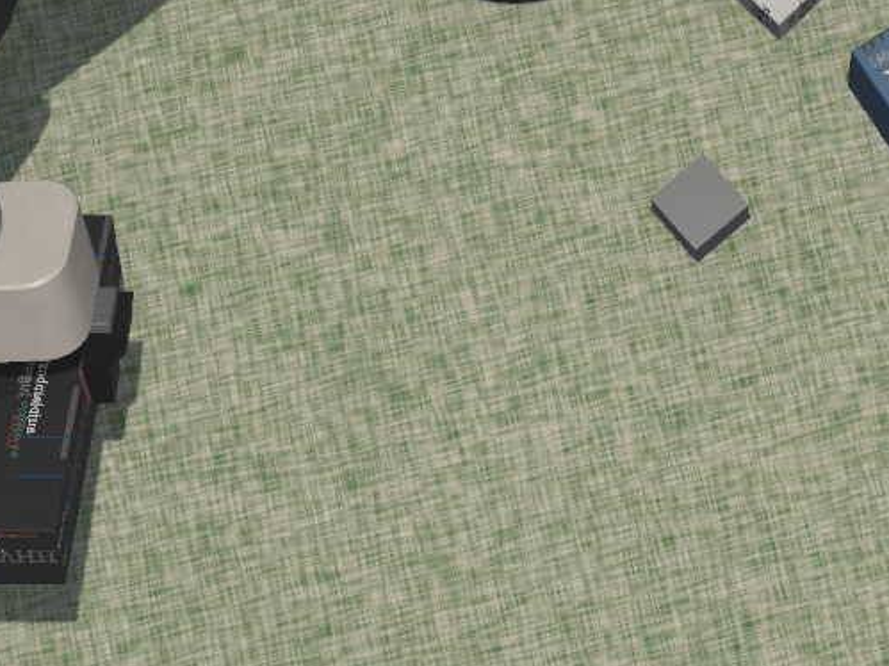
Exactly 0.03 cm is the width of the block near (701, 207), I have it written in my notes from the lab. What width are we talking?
Roughly 0.03 m. The 0.03 cm figure must have the wrong number or unit.
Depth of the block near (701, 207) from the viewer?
1.3 m
